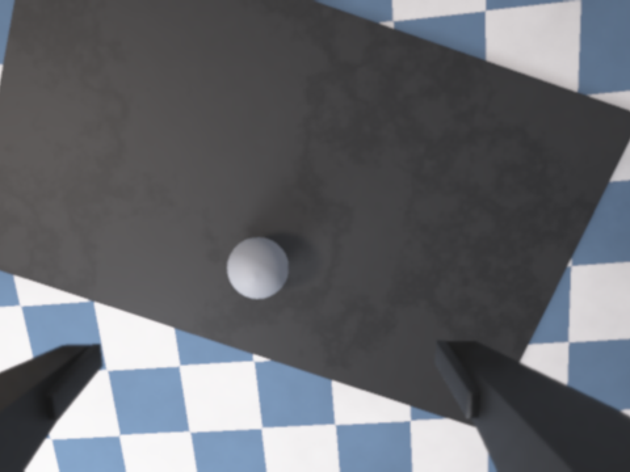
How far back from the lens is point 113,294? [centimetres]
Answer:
37.7 cm.
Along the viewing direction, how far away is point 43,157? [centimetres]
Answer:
35.3 cm.
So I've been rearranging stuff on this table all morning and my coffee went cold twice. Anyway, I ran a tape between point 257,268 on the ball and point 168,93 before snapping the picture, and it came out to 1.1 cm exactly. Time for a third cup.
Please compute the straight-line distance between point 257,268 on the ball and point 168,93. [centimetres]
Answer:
That 1.1 cm doesn't fit this picture. I'd estimate 13.7 cm.
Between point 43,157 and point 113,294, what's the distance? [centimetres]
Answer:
11.3 cm.
